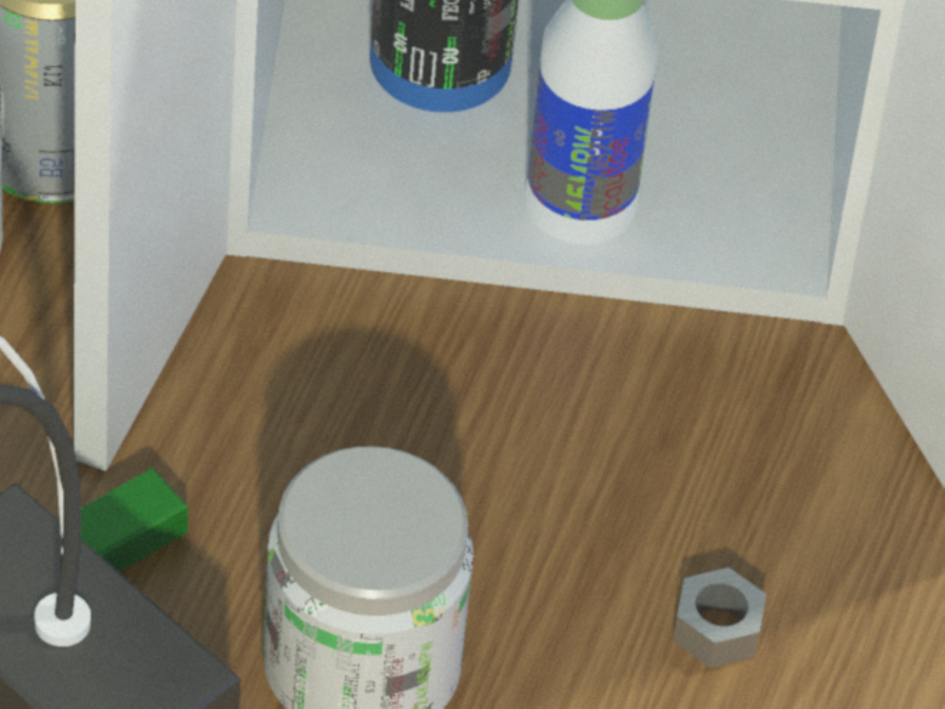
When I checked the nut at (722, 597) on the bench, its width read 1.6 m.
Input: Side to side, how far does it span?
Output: About 0.03 m, going by the photo. Is 1.6 m a typo?
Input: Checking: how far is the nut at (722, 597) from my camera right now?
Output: Roughly 1.81 m
